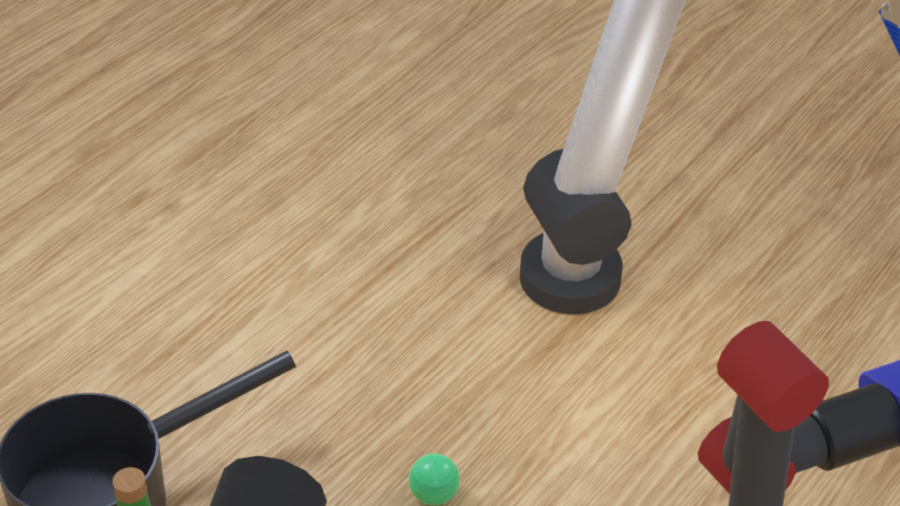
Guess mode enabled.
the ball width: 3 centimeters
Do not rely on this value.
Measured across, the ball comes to 6 centimeters.
